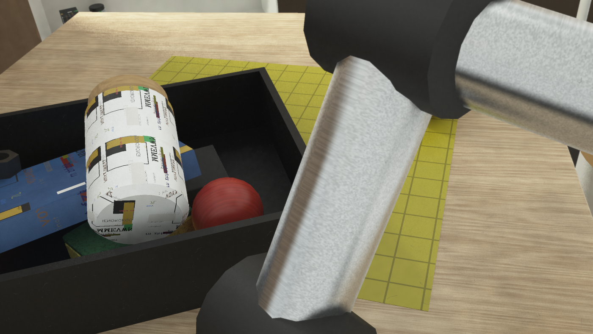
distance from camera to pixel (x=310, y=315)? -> That's 28.4 cm.
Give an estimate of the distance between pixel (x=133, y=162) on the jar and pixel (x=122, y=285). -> The distance is about 9.4 cm.
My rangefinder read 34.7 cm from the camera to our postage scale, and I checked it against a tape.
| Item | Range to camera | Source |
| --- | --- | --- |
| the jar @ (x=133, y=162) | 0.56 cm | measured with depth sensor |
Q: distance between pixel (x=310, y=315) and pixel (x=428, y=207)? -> 29.8 cm
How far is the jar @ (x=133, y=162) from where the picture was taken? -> That 0.56 cm doesn't fit this picture. I'd estimate 44 cm.
